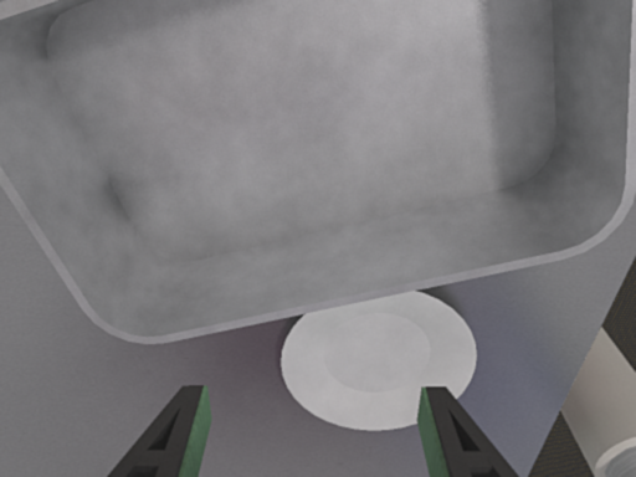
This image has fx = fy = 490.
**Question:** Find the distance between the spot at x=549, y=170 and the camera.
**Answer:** Roughly 13 inches.

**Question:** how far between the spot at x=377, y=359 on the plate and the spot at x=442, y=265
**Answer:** Roughly 7 inches.

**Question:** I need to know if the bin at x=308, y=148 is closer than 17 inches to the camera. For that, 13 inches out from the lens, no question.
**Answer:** Yes.

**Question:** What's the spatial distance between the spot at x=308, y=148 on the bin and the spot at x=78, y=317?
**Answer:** Roughly 10 inches.

